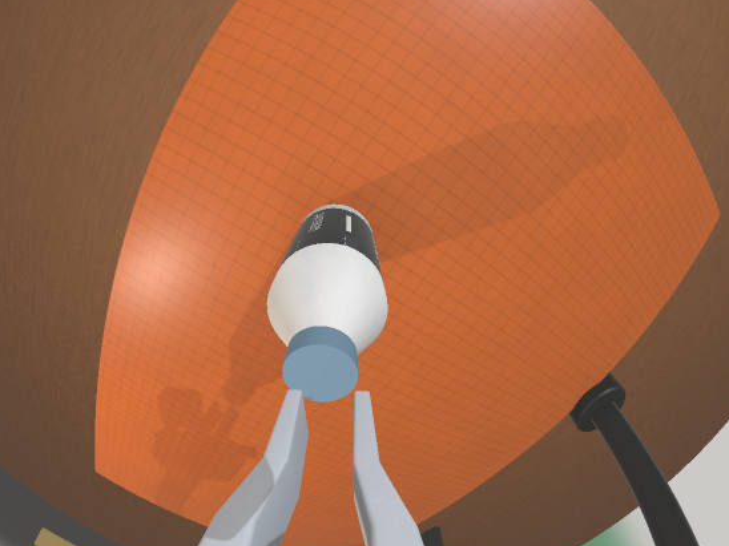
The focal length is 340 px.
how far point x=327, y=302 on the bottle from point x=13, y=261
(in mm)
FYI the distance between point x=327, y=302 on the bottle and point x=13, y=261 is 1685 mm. 1685 mm
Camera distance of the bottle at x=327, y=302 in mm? roughly 145 mm
